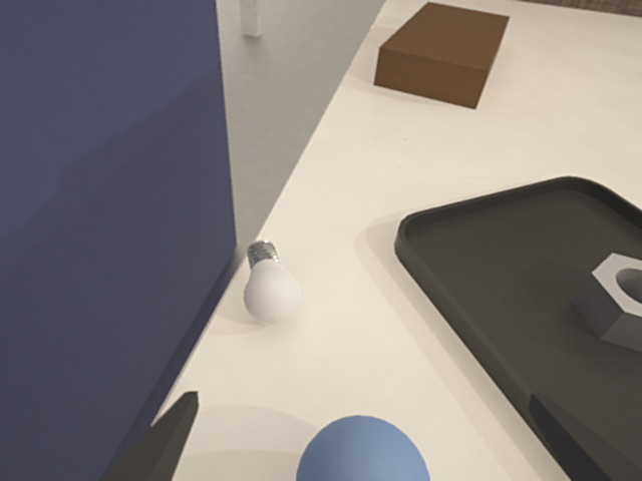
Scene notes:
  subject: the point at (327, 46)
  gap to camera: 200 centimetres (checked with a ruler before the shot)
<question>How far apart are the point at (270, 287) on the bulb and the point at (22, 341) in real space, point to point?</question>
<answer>Straight line: 39 centimetres.</answer>
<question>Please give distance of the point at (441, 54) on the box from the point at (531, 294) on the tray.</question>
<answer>I get 19 centimetres.</answer>
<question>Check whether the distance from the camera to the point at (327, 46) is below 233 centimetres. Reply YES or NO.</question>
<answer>YES</answer>
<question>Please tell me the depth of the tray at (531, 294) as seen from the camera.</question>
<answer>It's 17 centimetres away.</answer>
